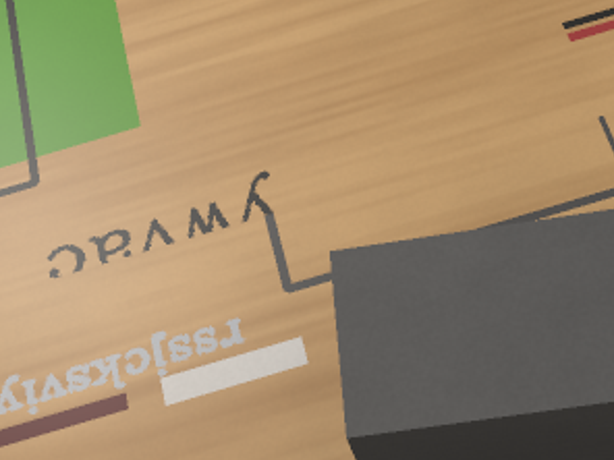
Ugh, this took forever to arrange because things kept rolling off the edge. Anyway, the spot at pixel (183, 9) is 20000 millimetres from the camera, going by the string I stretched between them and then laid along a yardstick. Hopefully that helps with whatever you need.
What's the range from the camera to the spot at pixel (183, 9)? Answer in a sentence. Roughly 263 millimetres. The 20000 millimetres figure must have the wrong number or unit.
